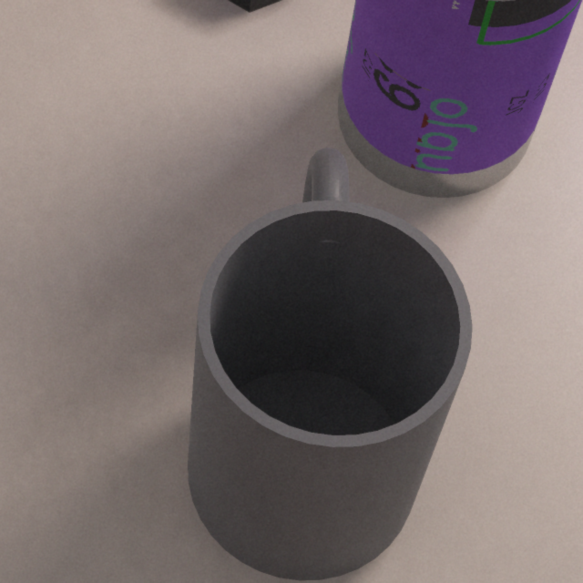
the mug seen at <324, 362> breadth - 0.066 meters.
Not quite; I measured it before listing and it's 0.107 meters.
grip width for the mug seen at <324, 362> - 0.107 meters.
